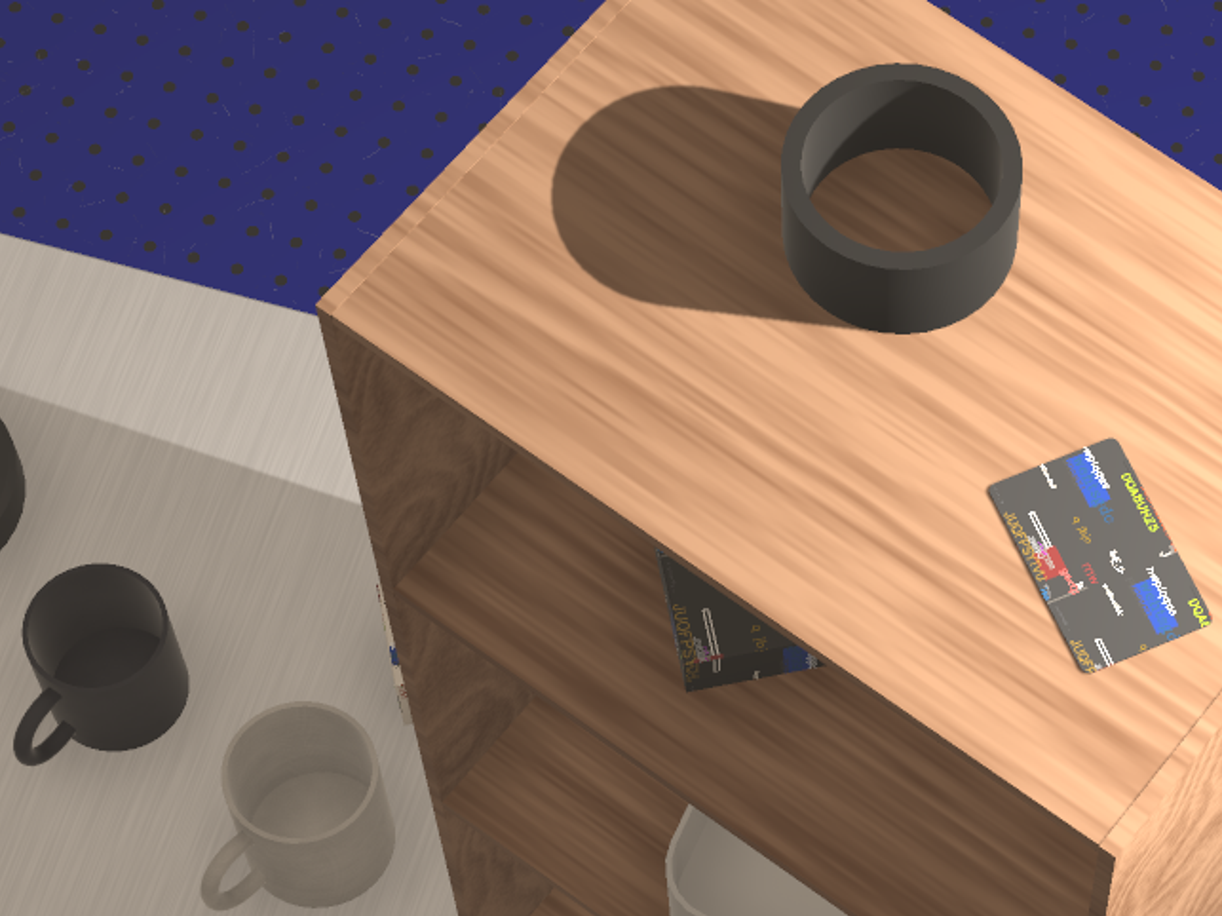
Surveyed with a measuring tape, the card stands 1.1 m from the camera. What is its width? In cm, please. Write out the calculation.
Distance from the camera = 110.0 cm, as given
Edges: (1039, 586), (1161, 523)
Span in pixels = √((1161 − 1039)² + (586 − 523)²) = 137 px
Focal length ≈ 3960 px
Real span = distance from the camera × span in pixels / focal length = 110.0 × 137 / 3960 = 3.8 cm
